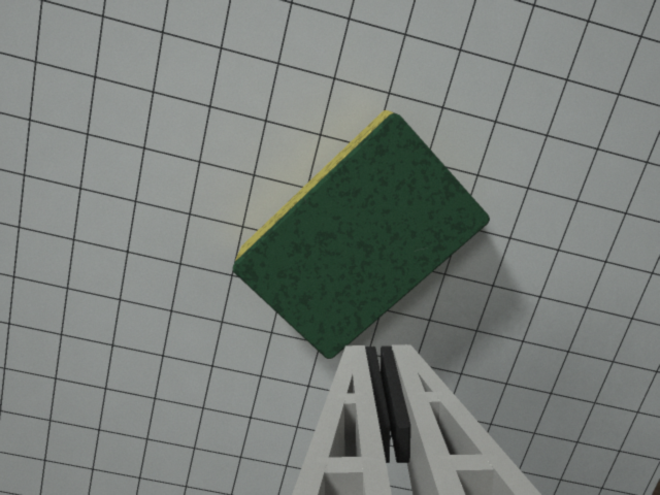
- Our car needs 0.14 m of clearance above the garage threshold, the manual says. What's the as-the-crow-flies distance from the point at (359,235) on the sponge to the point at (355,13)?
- The direct distance between the point at (359,235) on the sponge and the point at (355,13) works out to 0.088 m.
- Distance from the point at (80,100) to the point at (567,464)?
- The direct distance between the point at (567,464) and the point at (80,100) works out to 0.287 m.
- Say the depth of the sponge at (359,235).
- Along the camera's viewing axis, the sponge at (359,235) is 0.215 m out.
